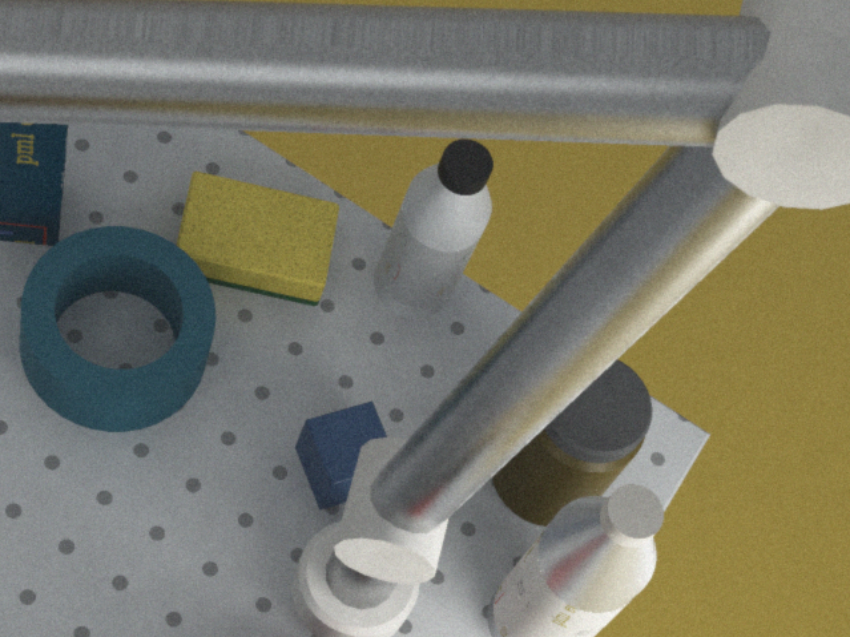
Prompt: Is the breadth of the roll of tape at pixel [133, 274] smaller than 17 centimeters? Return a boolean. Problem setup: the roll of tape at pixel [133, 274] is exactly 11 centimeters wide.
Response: True

